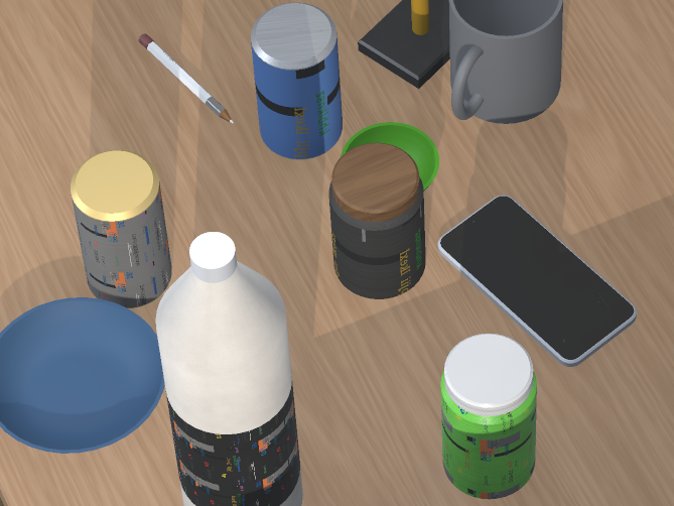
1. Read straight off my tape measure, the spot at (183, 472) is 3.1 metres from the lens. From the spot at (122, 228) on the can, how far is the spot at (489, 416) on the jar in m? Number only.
0.4
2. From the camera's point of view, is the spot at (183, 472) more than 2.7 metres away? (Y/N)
Y
